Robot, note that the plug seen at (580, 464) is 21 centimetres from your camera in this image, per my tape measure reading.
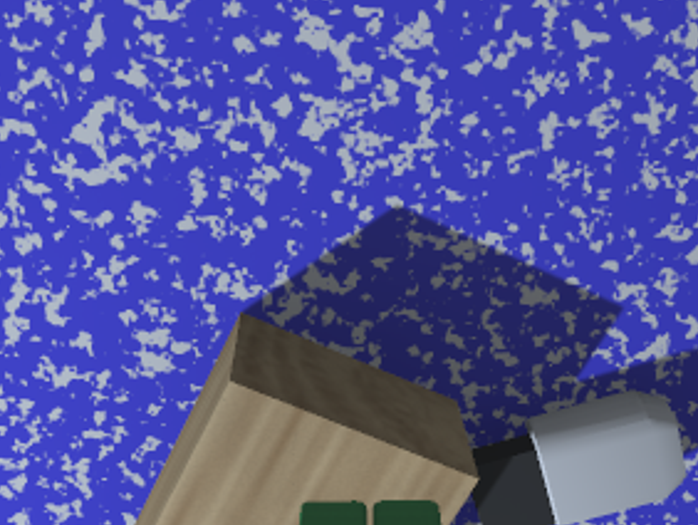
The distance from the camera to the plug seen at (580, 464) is 21 centimetres.
